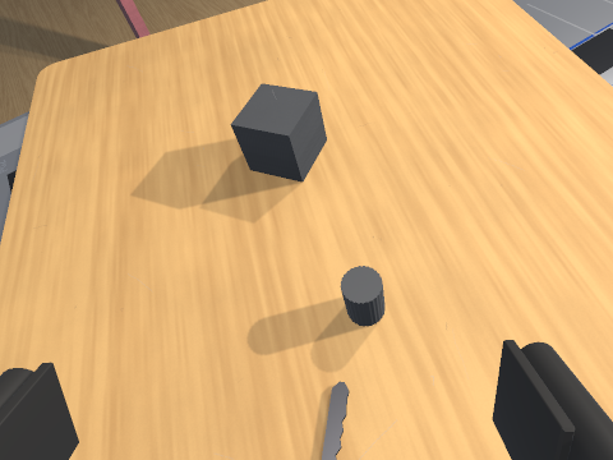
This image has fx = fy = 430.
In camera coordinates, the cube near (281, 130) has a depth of 222 mm.
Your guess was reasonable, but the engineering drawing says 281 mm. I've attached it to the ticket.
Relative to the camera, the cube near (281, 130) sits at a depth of 281 mm.
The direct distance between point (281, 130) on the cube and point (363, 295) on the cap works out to 124 mm.
